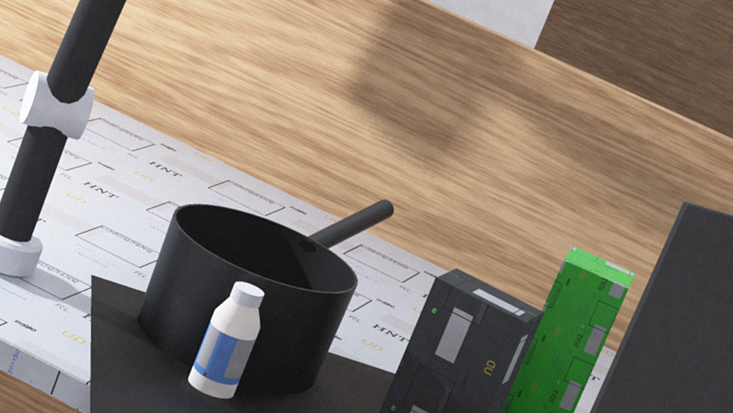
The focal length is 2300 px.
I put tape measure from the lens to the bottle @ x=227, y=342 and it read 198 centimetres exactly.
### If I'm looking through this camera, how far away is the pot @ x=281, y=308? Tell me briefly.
Depth: 202 centimetres.

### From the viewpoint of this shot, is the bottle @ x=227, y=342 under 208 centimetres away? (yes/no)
yes

